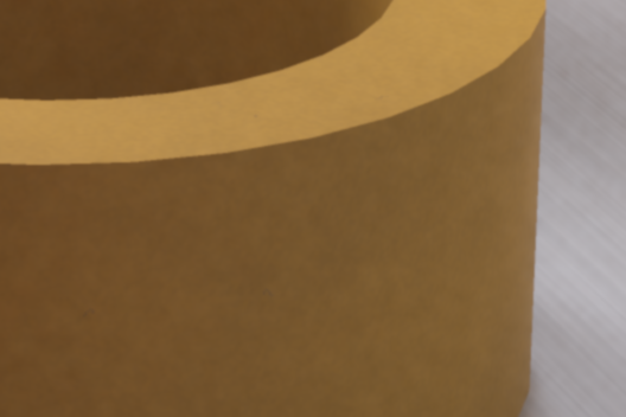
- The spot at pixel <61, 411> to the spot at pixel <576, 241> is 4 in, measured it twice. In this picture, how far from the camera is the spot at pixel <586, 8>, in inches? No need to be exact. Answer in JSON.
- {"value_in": 19}
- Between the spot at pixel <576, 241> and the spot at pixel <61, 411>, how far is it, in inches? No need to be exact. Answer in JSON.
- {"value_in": 4}
